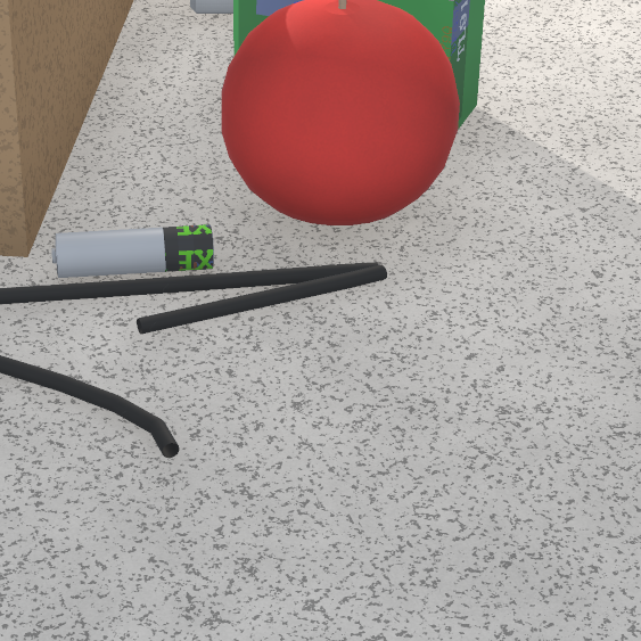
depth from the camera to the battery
571 mm.
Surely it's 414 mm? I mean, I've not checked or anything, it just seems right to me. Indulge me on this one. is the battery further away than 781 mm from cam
Nope.
